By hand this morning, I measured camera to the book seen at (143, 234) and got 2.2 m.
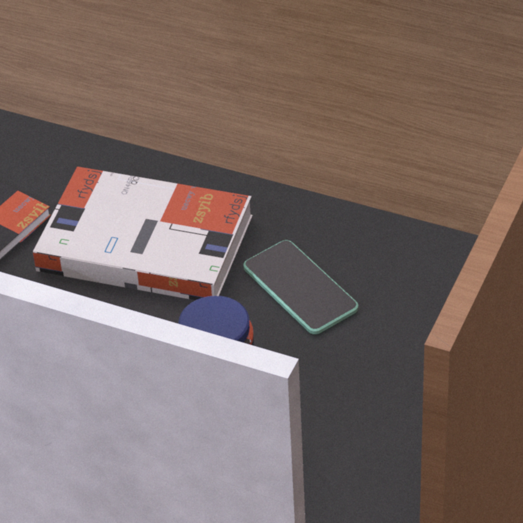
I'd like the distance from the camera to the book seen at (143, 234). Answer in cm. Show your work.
Distance from the camera = 220.0 cm, as given
Answer: 220.0 cm
